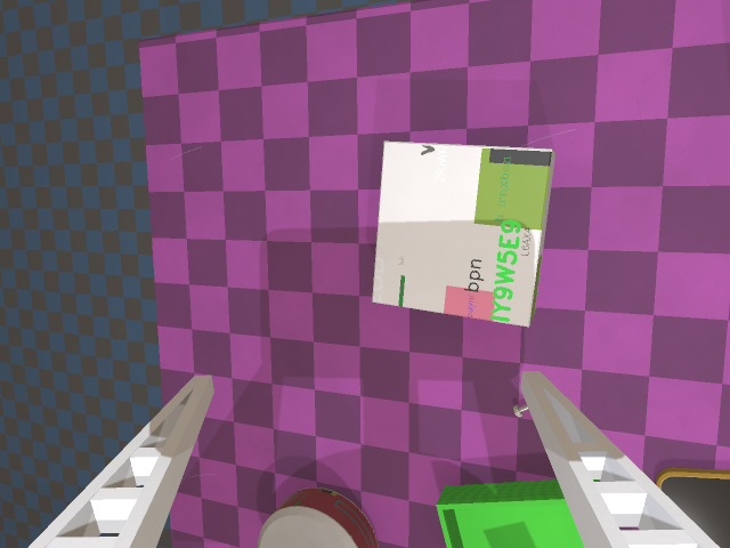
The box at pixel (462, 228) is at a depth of 0.302 m.
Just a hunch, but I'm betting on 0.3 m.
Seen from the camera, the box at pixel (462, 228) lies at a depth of 0.302 m.
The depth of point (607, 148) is 0.305 m.
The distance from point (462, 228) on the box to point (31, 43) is 1.448 m.
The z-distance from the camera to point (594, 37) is 0.3 m.
